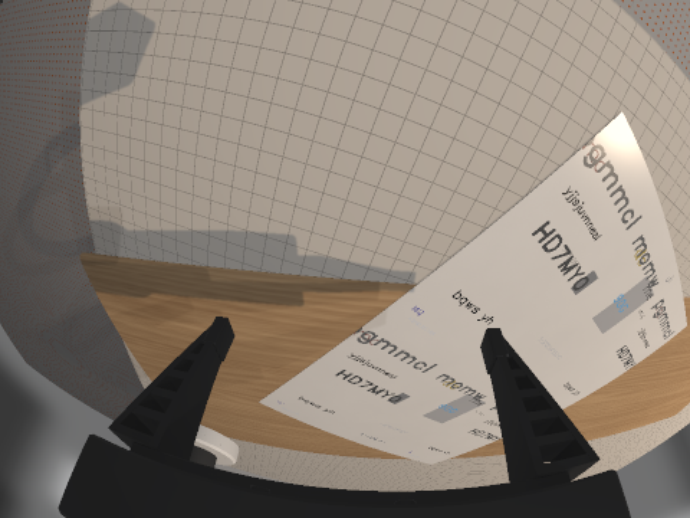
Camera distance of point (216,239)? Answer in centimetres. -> 14.6 cm
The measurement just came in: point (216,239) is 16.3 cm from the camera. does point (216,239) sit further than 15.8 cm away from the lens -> yes
